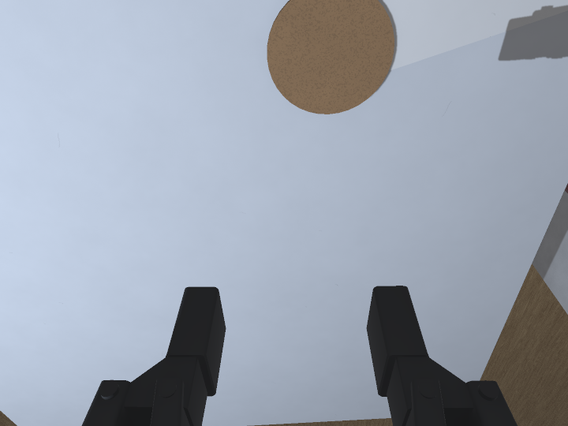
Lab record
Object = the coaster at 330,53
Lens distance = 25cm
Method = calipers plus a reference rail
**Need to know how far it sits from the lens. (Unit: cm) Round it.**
25cm.

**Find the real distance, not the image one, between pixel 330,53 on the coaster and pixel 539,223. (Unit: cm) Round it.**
About 24cm.

